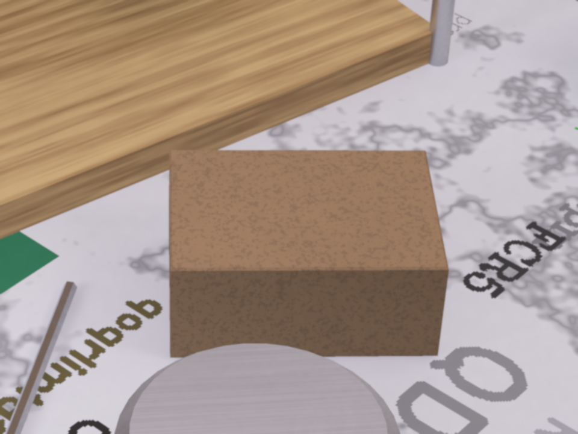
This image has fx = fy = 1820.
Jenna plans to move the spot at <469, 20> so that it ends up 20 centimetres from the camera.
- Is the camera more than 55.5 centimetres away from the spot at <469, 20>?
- yes
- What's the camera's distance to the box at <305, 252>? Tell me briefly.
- About 62.9 centimetres from the camera.
